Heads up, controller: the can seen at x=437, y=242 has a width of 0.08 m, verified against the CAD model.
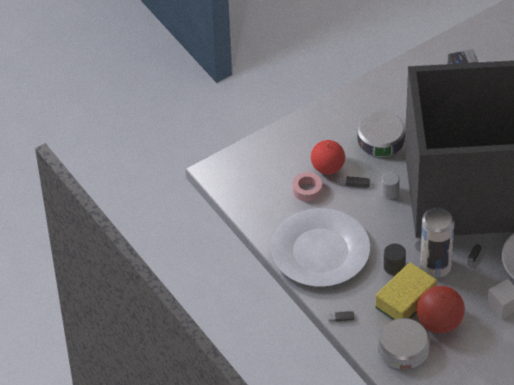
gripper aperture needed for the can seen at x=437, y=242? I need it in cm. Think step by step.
Physical size ≈ 8.0 cm (given)
So the width is 8.0 cm.
